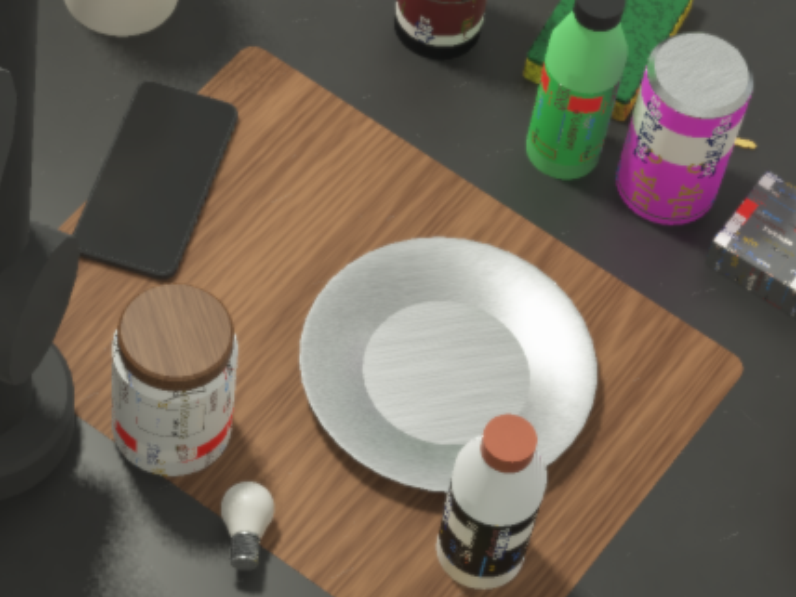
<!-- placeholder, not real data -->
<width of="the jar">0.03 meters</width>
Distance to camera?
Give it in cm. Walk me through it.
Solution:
Physical size: about 6.9 cm
Edges: (112, 379), (235, 379)
Size in pixels = 235 - 112 = 123 px
Focal length: about 2600 px
Distance = focal length * physical size / size in pixels = 2600 * 6.9 / 123 = 145.9 cm
